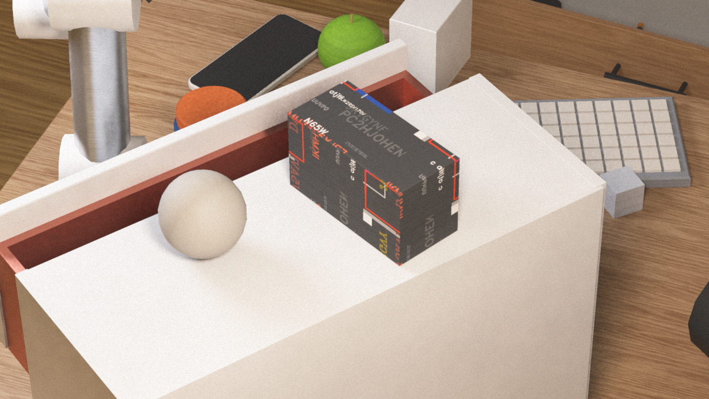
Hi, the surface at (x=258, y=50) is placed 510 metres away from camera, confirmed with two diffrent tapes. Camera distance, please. Roughly 2.44 metres. The 510 metres figure must have the wrong number or unit.
